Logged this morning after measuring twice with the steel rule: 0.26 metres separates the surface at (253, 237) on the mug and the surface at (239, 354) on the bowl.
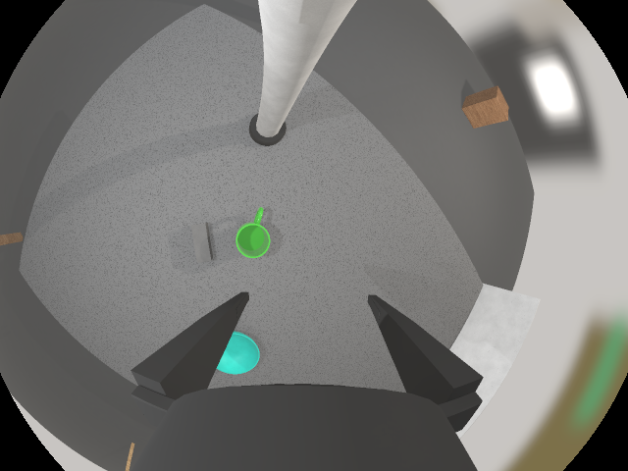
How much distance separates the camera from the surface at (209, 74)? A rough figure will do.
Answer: 0.32 metres
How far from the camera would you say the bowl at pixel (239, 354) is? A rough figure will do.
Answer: 0.4 metres
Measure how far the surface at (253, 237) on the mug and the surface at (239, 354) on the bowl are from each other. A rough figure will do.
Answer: 0.26 metres
